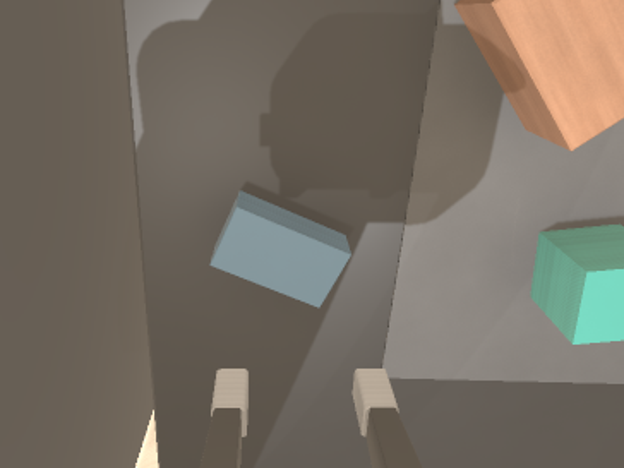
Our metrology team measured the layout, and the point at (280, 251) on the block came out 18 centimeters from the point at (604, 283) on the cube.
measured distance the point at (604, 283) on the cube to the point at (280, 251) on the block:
18 centimeters
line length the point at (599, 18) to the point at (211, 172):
20.6 centimeters
